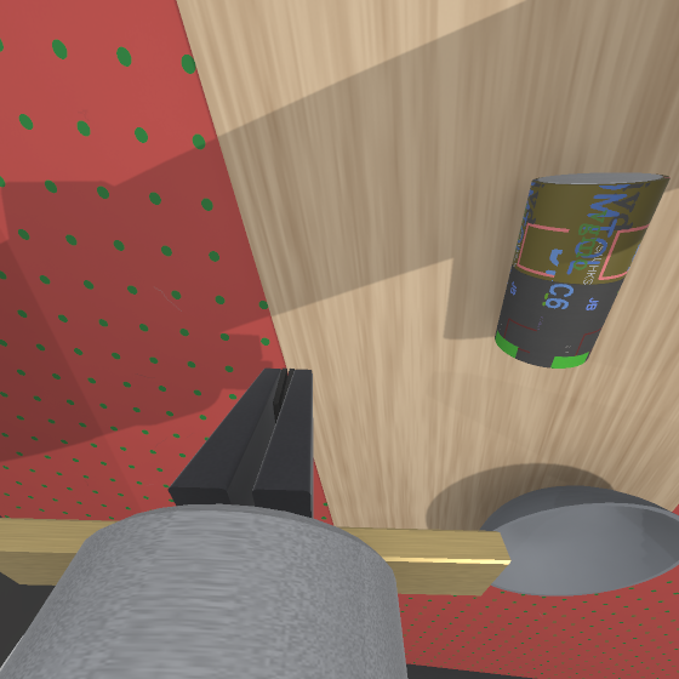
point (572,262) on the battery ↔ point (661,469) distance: 190 mm
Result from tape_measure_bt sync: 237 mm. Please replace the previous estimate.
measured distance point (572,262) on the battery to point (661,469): 237 mm
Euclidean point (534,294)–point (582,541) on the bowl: 294 mm
